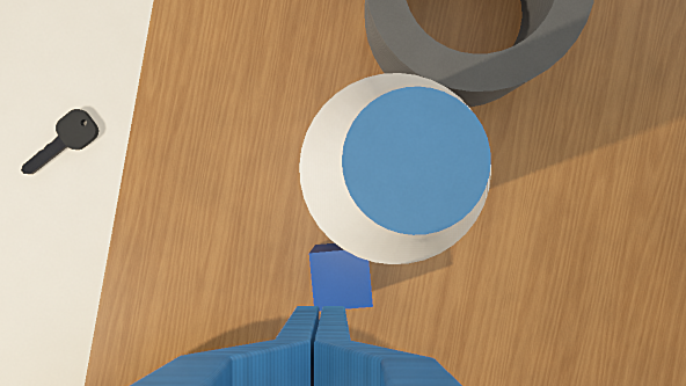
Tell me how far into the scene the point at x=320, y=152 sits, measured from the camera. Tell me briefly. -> Somewhere near 0.13 m.
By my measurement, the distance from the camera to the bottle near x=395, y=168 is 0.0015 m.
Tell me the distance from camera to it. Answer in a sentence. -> It looks closer to 0.09 m, so I'd double-check that 0.0015 m.
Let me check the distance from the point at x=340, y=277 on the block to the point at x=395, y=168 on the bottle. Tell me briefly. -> 0.16 m
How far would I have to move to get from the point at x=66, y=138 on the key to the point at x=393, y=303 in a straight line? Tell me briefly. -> 0.23 m or so.
